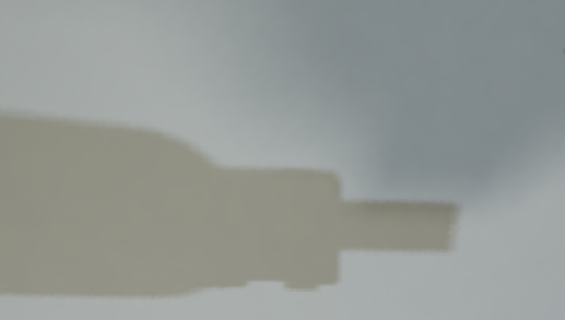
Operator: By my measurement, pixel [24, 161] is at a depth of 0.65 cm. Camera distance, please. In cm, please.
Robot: About 11.8 cm, going by the photo. Is 0.65 cm a typo?
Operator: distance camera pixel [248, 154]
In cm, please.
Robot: The camera is 11.4 cm from pixel [248, 154].
